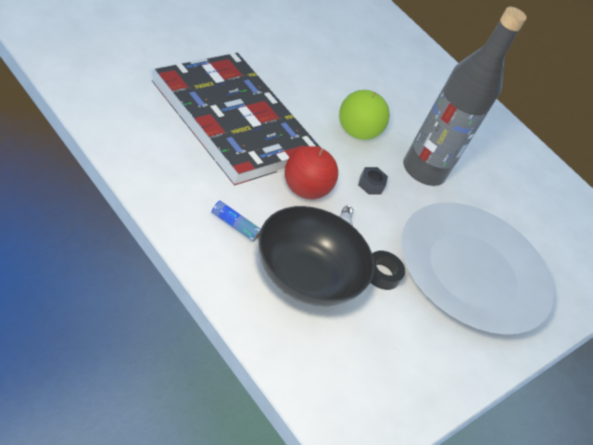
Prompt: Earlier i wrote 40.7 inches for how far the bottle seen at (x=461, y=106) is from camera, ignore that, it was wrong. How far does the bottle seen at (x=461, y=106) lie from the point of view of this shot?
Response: around 48.3 inches

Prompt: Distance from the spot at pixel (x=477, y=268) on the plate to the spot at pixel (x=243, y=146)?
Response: around 15 inches

